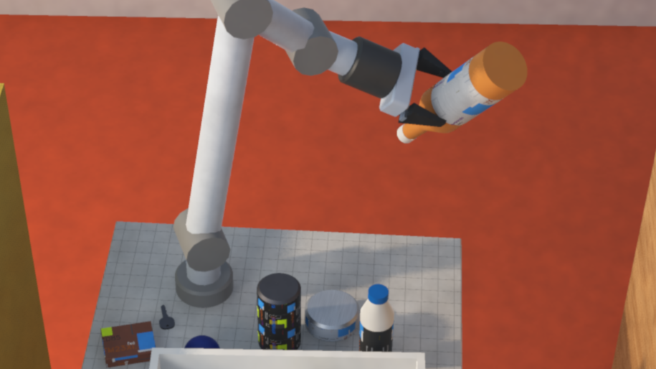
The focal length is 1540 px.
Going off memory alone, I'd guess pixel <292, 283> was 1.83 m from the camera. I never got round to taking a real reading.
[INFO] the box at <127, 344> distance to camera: 2.34 m
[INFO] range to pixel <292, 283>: 2.3 m
